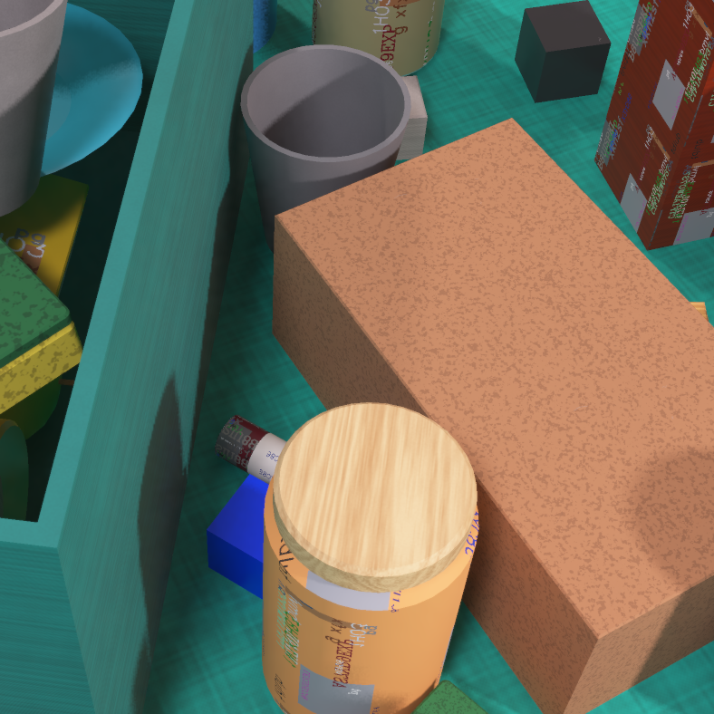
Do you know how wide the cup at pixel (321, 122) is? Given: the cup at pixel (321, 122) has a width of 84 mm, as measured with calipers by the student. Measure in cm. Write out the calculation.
Physical span ≈ 8.4 cm (given)
So the width is 8.4 cm.
